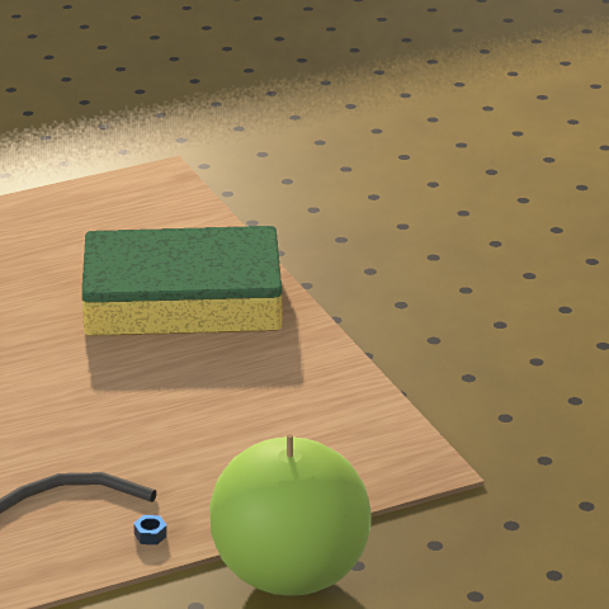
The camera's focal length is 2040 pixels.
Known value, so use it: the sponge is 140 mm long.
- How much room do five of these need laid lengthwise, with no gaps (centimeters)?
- 70 cm.
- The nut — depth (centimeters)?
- 126.3 cm.
